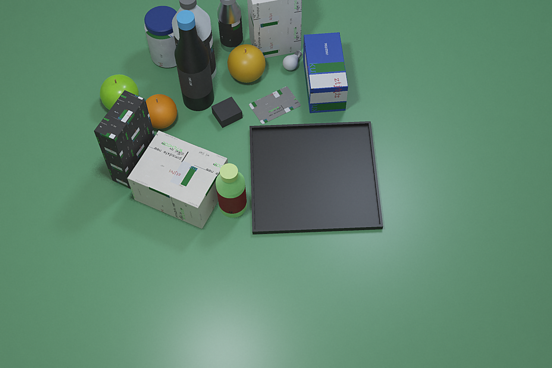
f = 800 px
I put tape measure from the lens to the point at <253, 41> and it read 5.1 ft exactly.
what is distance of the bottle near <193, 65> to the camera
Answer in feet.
That's 4.6 ft.

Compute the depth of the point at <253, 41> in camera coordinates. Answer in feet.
Depth: 5.1 ft.

